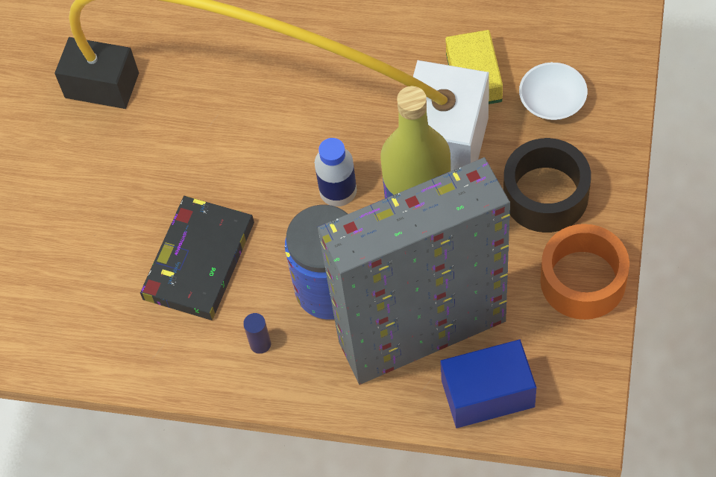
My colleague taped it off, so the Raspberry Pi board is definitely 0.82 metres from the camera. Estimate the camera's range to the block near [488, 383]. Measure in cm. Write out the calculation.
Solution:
True size ≈ 9.6 cm
Edges: (446, 394), (531, 372)
Size in the image = √((531 − 446)² + (394 − 372)²) = 88 px
Focal length ≈ 1630 px
Distance from the camera = focal length × true size / size in the image = 1630 × 9.6 / 88 = 177.8 cm
